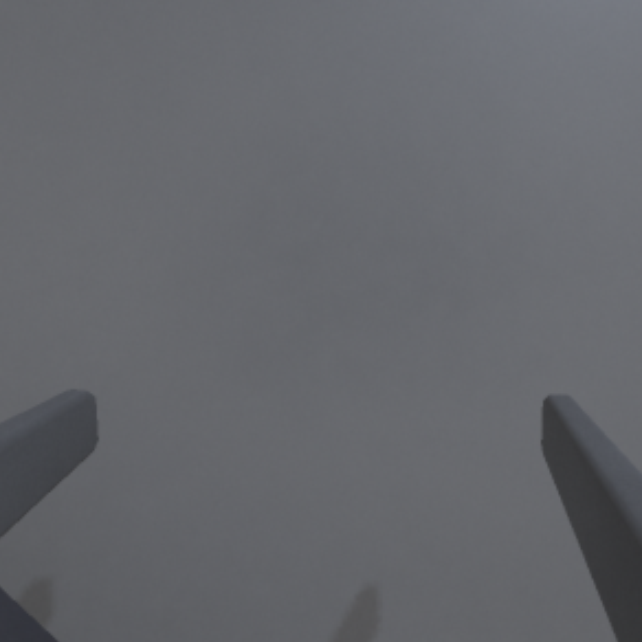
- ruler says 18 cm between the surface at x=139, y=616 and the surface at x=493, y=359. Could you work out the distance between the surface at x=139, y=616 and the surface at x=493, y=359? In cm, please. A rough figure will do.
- 18 cm
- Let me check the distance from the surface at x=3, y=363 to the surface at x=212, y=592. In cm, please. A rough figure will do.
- About 12 cm
